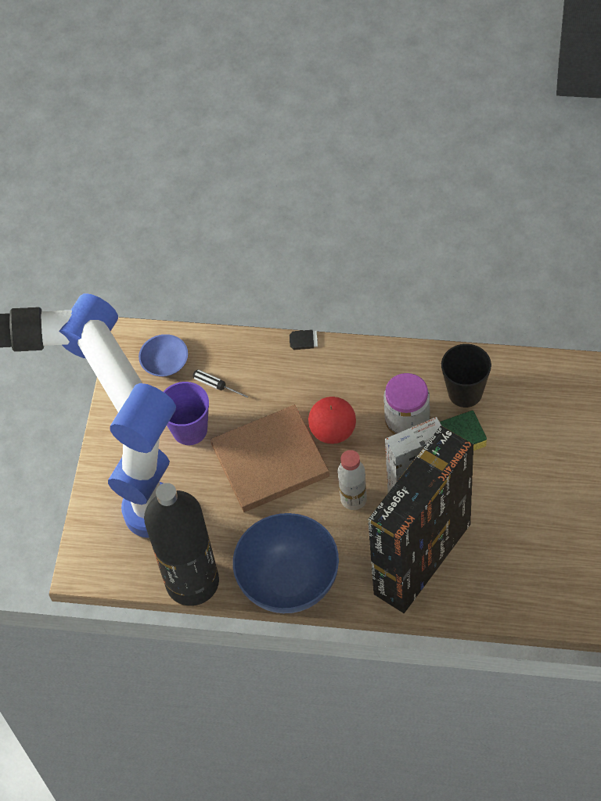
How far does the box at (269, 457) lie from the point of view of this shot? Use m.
2.83
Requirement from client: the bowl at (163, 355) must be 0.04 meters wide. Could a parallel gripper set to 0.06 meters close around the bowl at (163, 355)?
No.
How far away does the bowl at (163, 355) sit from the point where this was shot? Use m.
2.97
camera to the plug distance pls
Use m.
2.96
